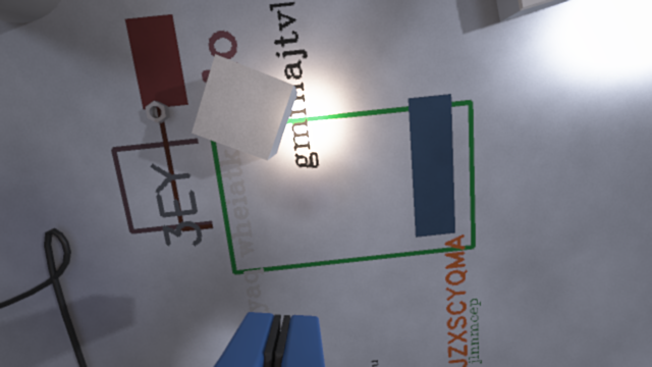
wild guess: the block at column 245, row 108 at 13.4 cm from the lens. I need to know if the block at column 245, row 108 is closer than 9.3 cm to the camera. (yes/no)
no
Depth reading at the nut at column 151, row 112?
around 16.9 cm
